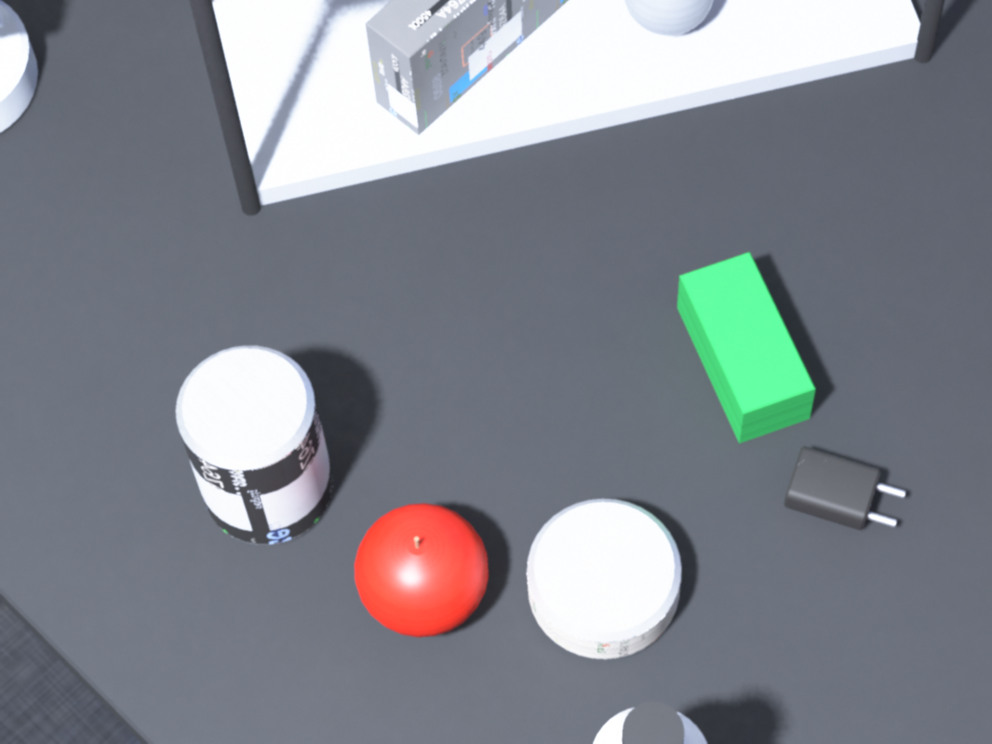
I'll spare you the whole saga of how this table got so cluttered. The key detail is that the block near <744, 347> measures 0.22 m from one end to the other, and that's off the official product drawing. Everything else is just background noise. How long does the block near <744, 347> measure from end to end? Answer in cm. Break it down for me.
Physical size: about 22.0 cm, as given
Answer: 22.0 cm
